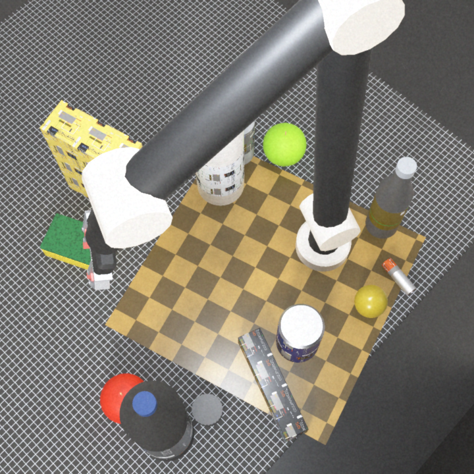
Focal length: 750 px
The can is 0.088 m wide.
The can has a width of 0.088 m.
